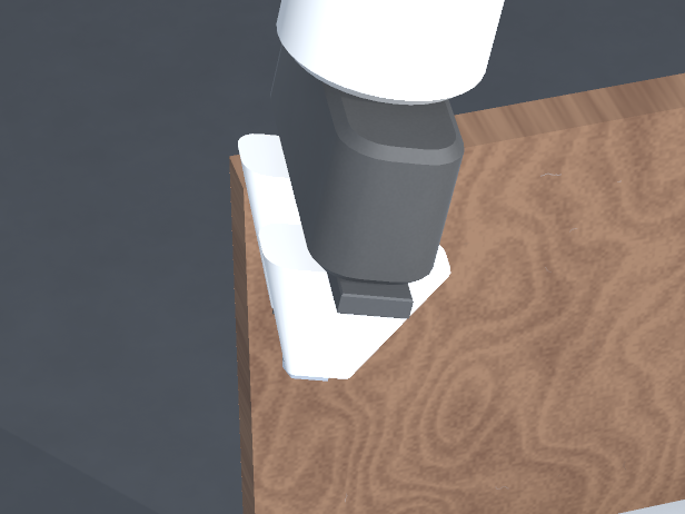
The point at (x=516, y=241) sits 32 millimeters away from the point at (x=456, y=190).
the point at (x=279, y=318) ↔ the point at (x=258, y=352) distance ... 303 millimeters
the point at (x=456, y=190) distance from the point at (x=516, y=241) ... 32 millimeters
